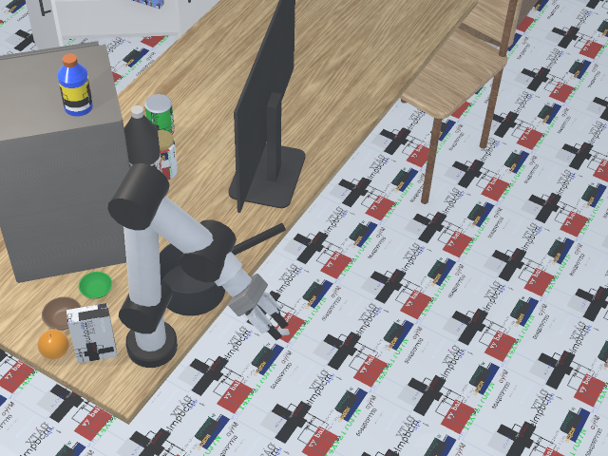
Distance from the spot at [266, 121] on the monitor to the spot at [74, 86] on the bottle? Roughly 0.59 m.
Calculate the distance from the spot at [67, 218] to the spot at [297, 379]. Roughly 1.18 m.
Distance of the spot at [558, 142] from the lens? Roughly 4.18 m.
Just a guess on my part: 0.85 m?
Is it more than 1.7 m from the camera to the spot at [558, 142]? Yes.
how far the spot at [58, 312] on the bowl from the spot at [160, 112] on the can Roughly 0.64 m.
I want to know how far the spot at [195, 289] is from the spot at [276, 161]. Roughly 0.42 m.
